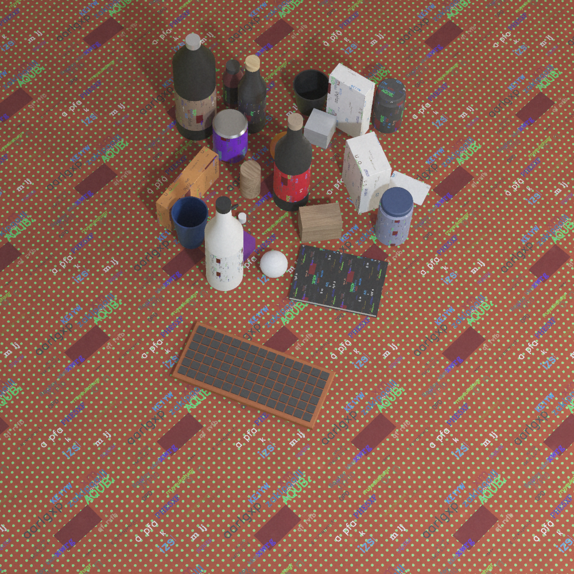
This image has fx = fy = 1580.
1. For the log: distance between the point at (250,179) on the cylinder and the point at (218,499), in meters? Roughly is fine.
They're about 0.7 m apart.
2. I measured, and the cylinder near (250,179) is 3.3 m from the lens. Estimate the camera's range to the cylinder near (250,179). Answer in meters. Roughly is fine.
3.3 m from the camera.
